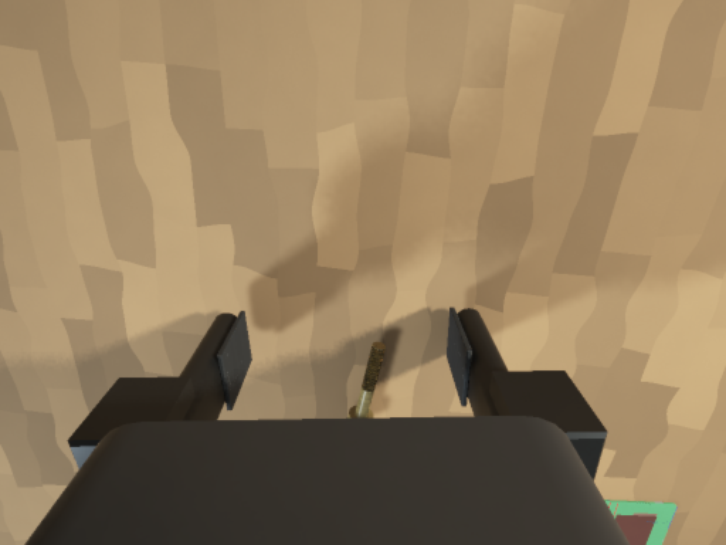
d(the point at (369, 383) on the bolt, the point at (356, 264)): 5.2 cm
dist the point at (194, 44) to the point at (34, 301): 12.9 cm
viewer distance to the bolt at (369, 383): 18 cm
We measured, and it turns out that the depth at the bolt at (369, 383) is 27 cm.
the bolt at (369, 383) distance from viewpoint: 27 cm
